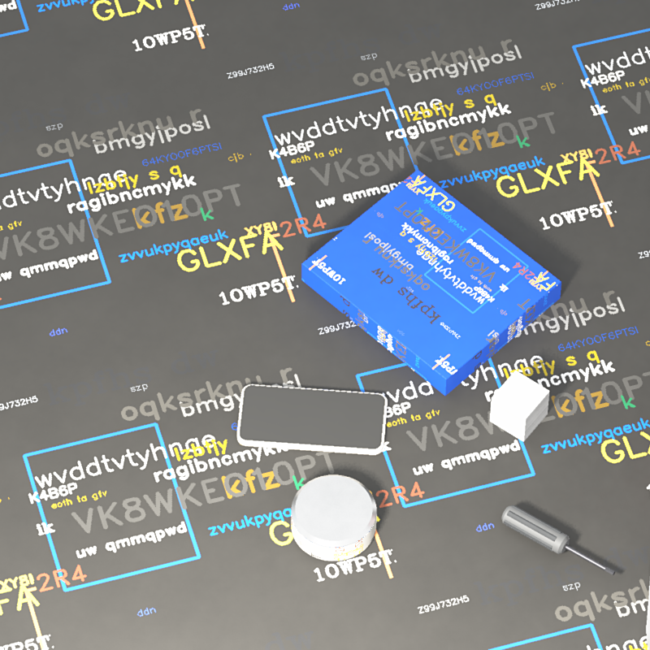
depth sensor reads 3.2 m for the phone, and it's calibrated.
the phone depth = 3.2 m
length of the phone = 0.11 m
